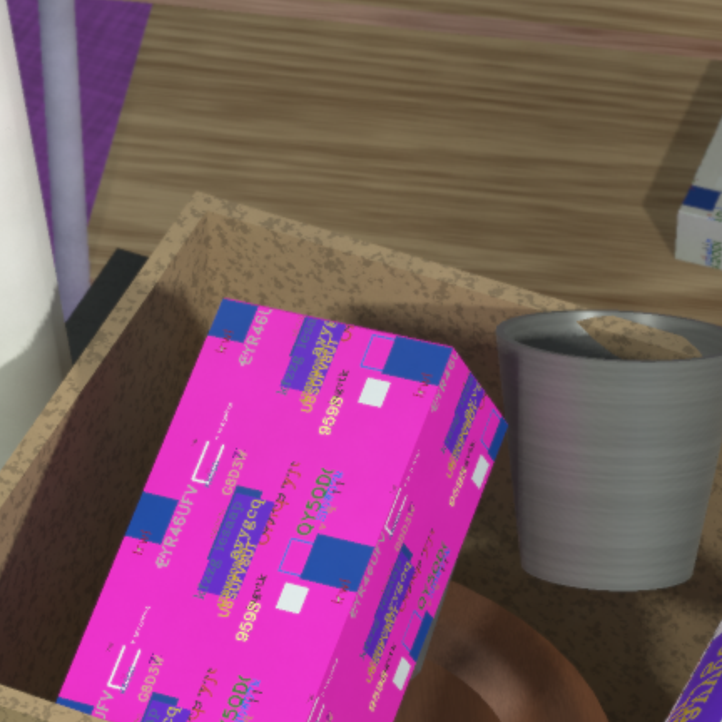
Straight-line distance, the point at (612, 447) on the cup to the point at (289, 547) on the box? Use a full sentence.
A straight line from the point at (612, 447) on the cup to the point at (289, 547) on the box would be 0.13 metres long.
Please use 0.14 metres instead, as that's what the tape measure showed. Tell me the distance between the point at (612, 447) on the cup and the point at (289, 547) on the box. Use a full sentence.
The segment joining the point at (612, 447) on the cup and the point at (289, 547) on the box has a length of 0.14 metres.
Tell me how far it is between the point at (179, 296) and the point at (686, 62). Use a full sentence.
In the real scene, the point at (179, 296) and the point at (686, 62) are separated by 1.3 metres, point to point.
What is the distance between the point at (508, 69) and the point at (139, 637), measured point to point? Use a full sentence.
The direct distance between the point at (508, 69) and the point at (139, 637) works out to 1.46 metres.
